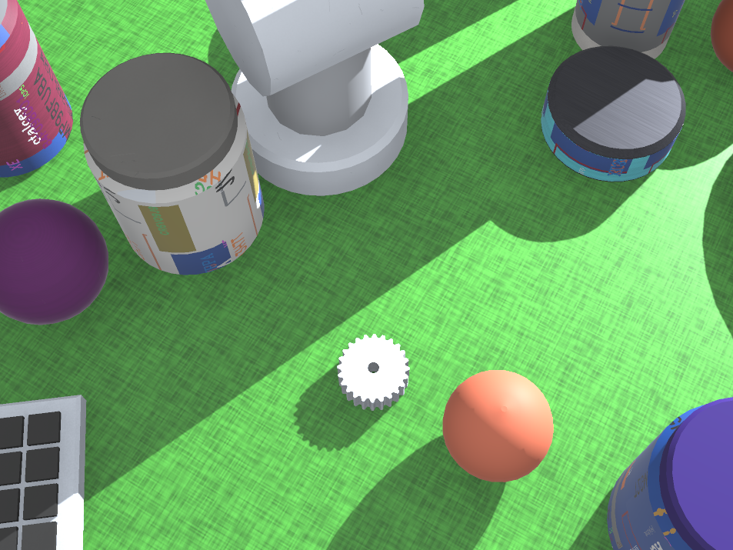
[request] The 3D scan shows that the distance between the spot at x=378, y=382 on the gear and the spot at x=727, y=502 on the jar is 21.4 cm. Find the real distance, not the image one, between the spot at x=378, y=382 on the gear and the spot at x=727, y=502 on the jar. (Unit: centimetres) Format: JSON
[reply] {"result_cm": 21.4}
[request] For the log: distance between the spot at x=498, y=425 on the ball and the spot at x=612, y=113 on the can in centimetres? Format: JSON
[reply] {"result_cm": 24.3}
